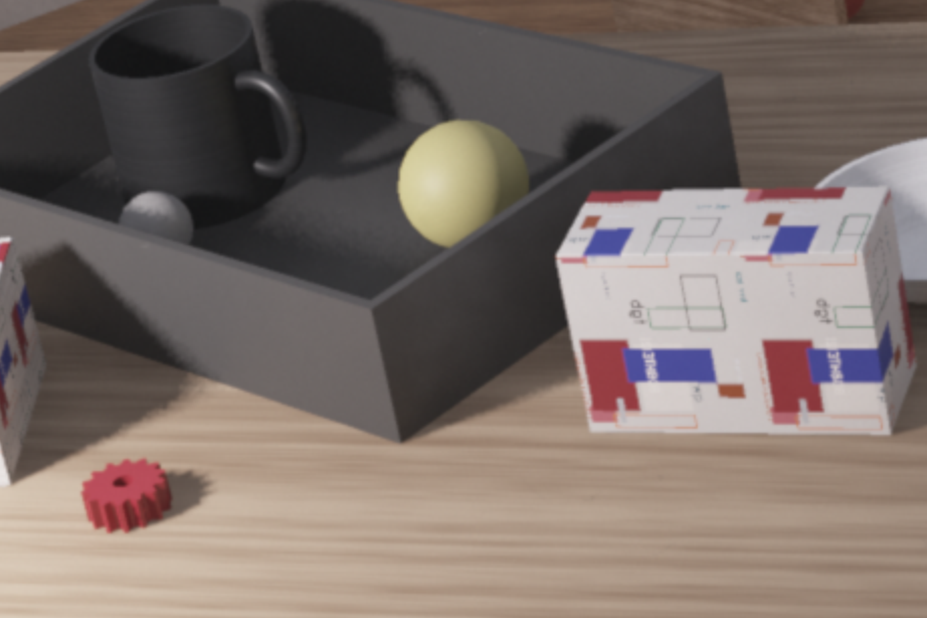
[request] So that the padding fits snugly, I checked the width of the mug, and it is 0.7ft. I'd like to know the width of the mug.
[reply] 0.7ft
